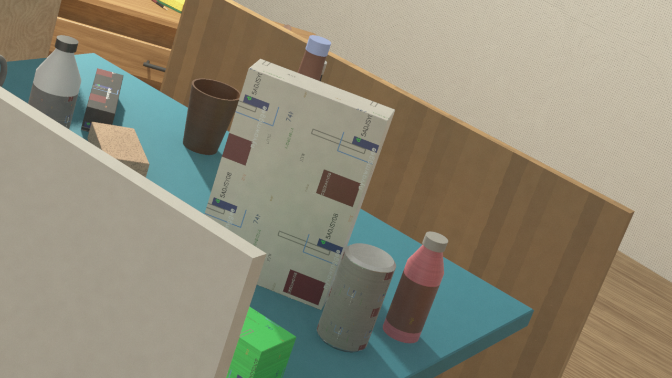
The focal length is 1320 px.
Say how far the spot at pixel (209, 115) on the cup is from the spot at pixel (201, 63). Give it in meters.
0.48 m

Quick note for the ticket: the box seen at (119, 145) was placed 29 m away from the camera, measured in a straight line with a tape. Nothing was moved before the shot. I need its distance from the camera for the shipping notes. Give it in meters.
I think there's been a mix-up: it looks like 1.91 m, not 29 m.

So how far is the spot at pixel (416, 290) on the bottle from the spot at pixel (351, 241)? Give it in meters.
0.28 m

